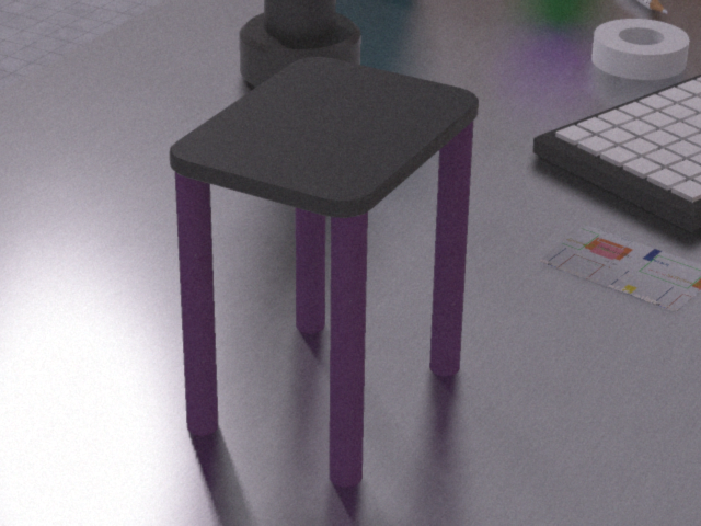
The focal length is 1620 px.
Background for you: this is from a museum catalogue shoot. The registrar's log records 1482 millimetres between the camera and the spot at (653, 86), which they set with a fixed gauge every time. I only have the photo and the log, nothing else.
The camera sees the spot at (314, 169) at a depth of 901 millimetres.
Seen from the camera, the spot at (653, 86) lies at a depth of 1482 millimetres.
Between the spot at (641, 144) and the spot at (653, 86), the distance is 172 millimetres.
